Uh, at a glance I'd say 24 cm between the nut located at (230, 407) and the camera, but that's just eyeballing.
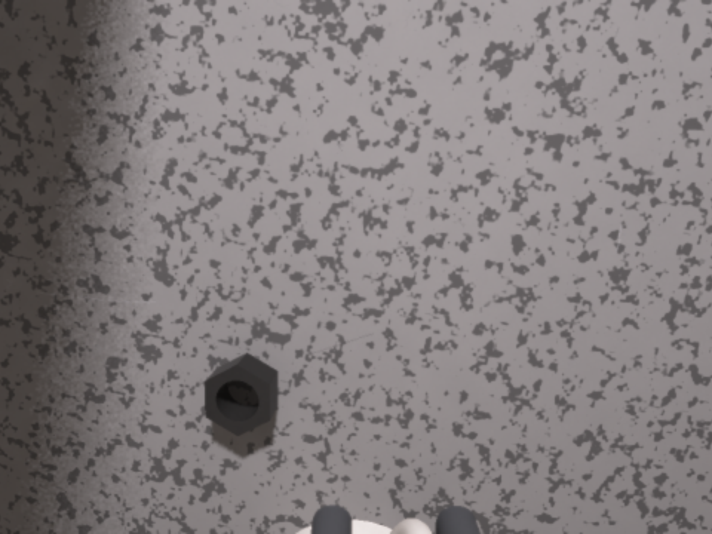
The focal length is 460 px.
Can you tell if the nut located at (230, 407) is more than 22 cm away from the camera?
Nope
